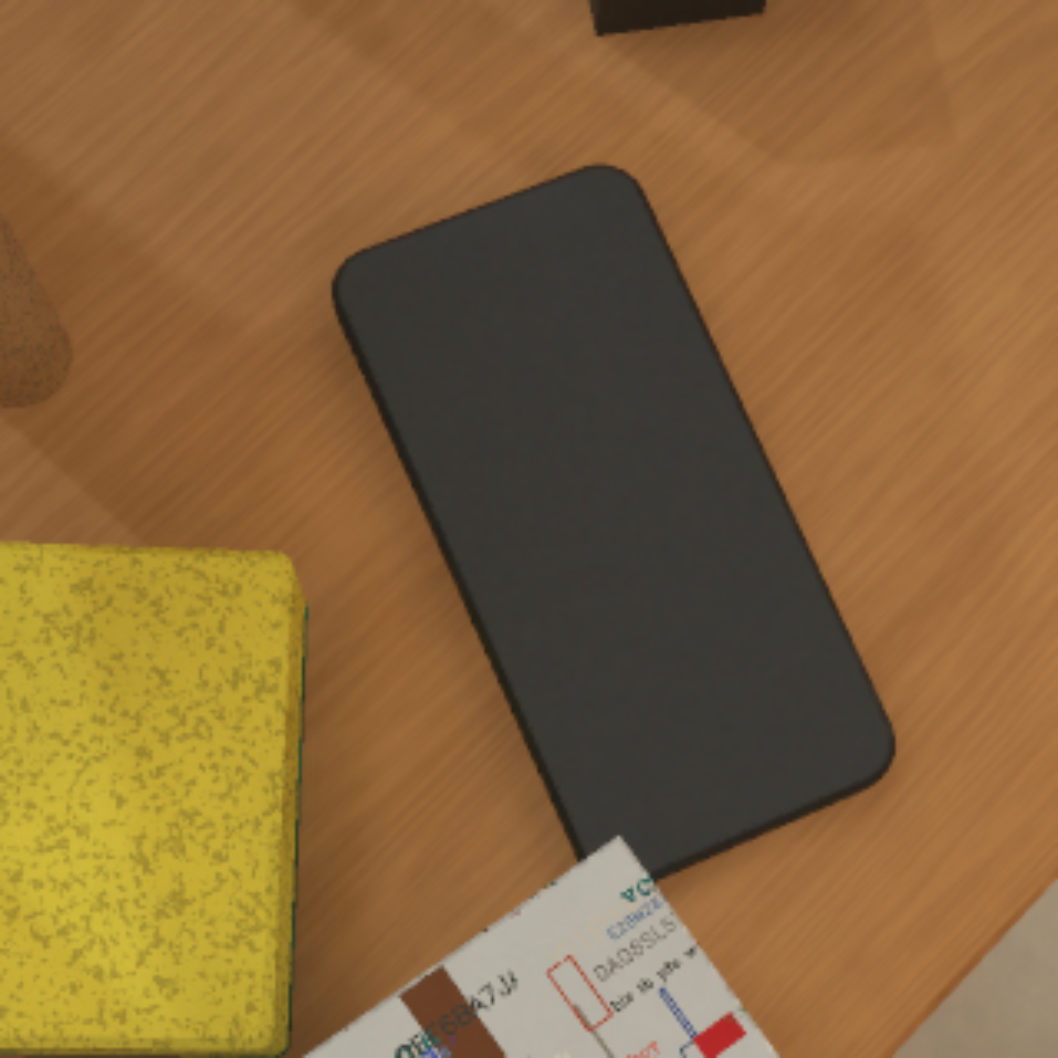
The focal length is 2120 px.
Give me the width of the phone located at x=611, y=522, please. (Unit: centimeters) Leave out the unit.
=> 7.1
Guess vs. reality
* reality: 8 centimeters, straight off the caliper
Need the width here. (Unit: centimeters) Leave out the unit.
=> 8
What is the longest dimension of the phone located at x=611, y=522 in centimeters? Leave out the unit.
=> 16.8
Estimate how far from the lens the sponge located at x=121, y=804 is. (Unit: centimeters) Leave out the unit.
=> 45
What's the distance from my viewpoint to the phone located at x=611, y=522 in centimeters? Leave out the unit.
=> 50.4
